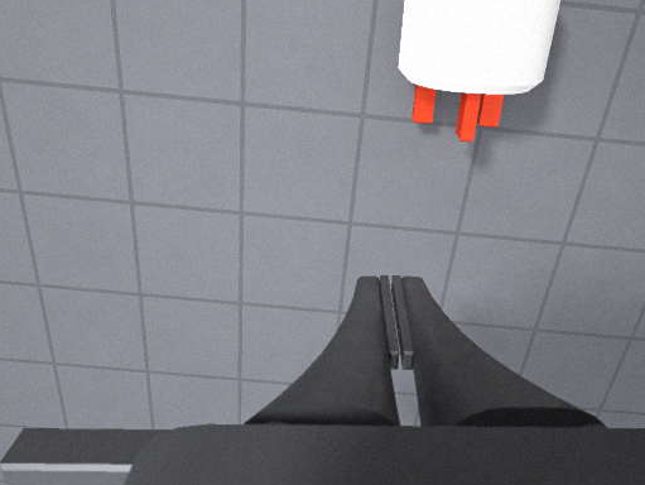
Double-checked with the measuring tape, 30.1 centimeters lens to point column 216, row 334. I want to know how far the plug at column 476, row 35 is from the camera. 17.5 centimeters
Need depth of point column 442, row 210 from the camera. 25.9 centimeters
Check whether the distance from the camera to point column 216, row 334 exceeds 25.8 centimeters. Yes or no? yes
